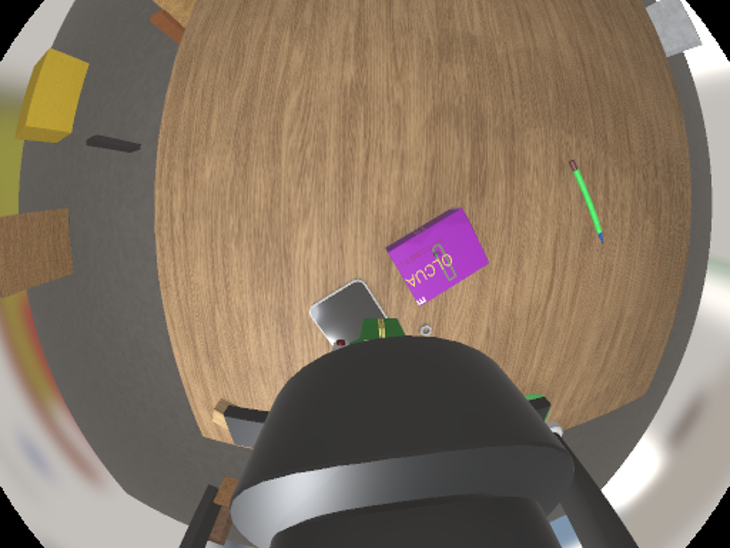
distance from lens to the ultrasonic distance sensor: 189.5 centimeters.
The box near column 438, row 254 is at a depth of 25.1 centimeters.
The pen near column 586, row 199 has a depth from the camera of 26.1 centimeters.
